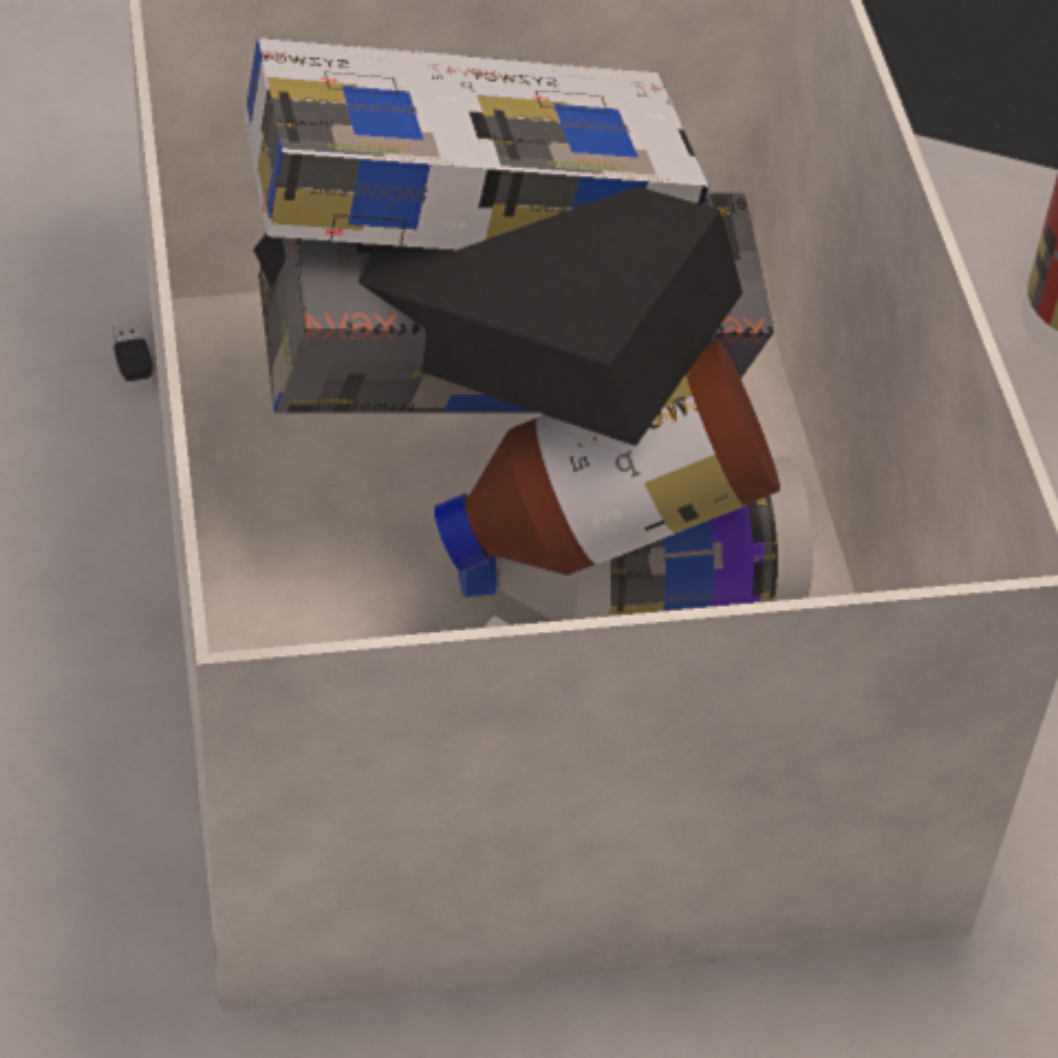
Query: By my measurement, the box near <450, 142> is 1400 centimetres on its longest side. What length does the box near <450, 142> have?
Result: About 18.2 centimetres, going by the photo. Is 1400 centimetres a typo?
